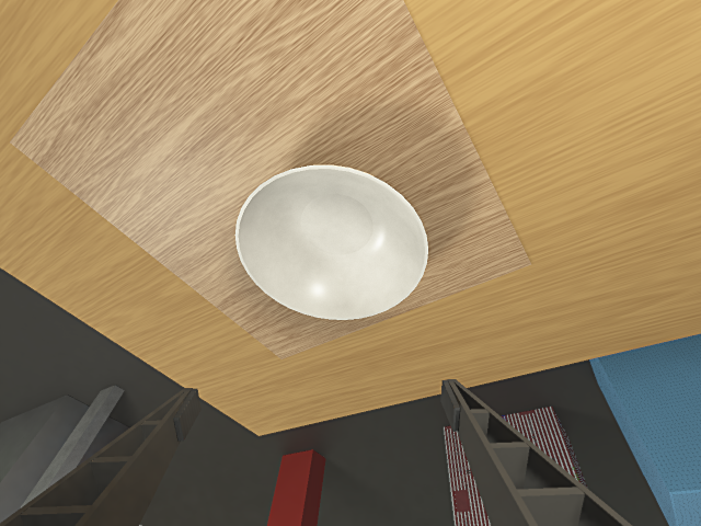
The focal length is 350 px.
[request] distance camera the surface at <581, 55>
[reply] 0.269m
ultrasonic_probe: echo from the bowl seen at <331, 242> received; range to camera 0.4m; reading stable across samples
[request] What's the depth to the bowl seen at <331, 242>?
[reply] 0.4m
